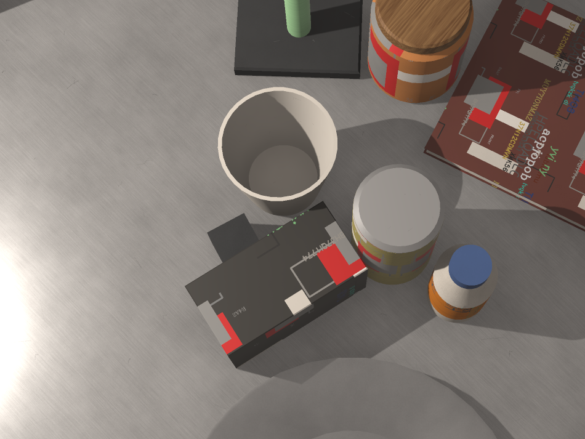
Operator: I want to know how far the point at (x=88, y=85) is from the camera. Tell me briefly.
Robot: Looks like 38.3 inches.
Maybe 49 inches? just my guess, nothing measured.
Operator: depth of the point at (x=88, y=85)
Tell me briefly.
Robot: 38.3 inches from the camera.
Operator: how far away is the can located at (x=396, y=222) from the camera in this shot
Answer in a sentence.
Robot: The depth is 31.7 inches.
